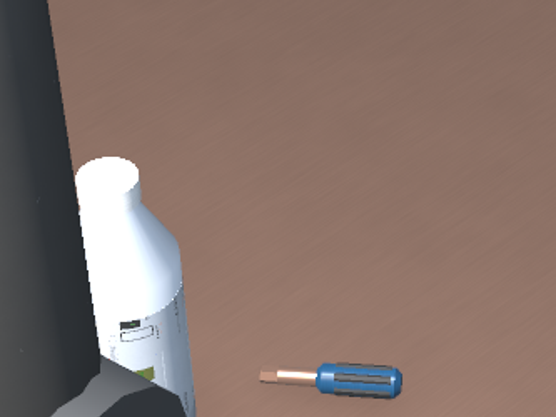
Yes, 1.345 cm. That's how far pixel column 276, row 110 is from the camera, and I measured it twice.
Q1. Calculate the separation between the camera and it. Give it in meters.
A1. That 1.345 cm doesn't fit this picture. I'd estimate 1.345 m.

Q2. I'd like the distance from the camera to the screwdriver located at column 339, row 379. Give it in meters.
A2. Roughly 1.137 m.

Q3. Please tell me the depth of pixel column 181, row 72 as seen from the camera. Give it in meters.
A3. Roughly 1.38 m.

